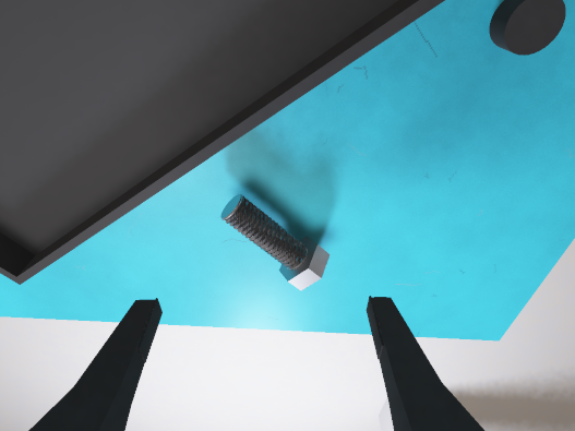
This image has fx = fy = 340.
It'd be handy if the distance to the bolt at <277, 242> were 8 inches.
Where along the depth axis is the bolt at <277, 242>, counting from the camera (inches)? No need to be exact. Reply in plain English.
The camera is 7 inches from the bolt at <277, 242>.

